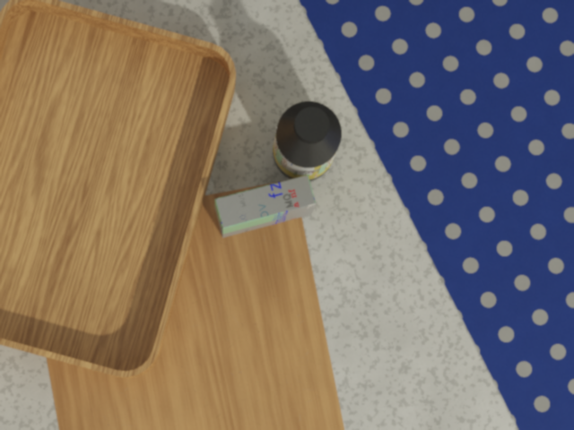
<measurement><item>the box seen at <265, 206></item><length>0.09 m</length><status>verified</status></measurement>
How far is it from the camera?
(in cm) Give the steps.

Real size = 9.0 cm, as given
Endpoints: (218, 218), (312, 193)
Size in the image = √((312 − 218)² + (218 − 193)²) = 97 px
Focal length ≈ 1540 px
Distance = focal length × real size ÷ size in the image = 1540 × 9.0 ÷ 97 = 142.9 cm
